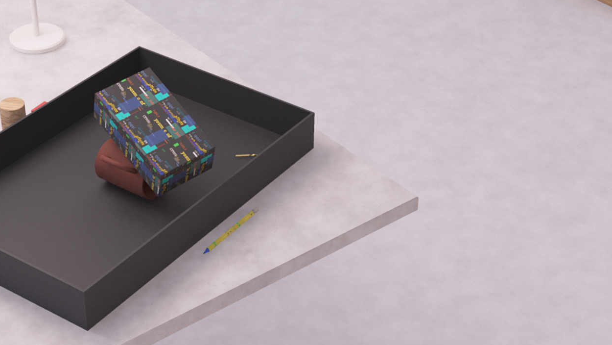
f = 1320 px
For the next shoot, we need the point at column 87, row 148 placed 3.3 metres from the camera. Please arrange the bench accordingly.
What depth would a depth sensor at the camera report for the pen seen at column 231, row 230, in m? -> About 2.15 metres.
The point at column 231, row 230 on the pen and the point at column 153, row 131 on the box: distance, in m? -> About 0.2 metres.
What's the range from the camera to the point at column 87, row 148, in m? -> About 2.35 metres.
